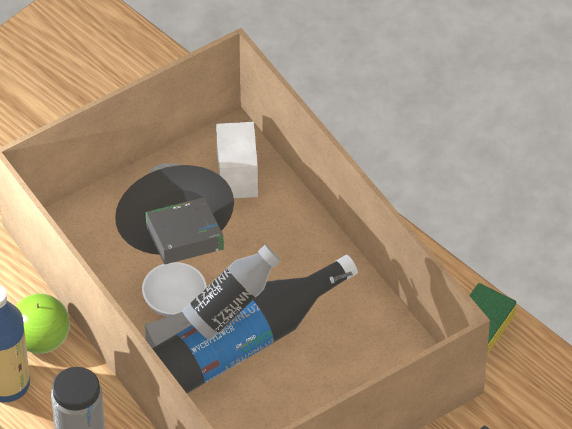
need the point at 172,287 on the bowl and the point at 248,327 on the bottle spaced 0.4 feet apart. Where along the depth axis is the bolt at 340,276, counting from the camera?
14.2 feet.
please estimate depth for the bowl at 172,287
14.5 feet.
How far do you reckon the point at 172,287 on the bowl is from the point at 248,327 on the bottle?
0.6 feet.
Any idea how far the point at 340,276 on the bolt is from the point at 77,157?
1.4 feet.
